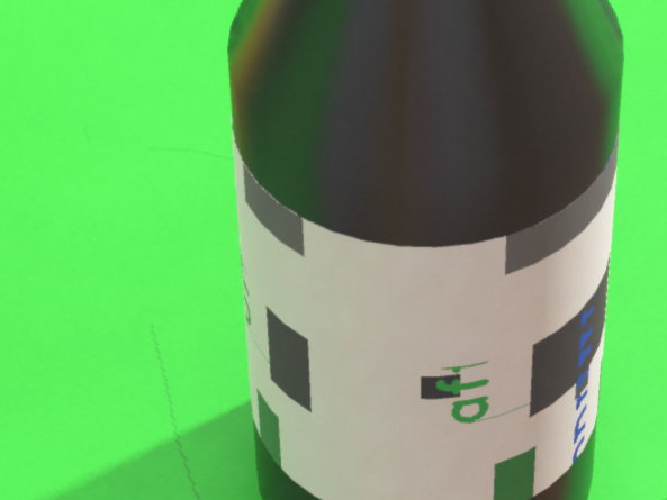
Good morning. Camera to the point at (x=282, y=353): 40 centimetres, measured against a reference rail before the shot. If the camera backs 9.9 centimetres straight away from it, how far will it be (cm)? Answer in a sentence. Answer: That comes to 49.9 centimetres.
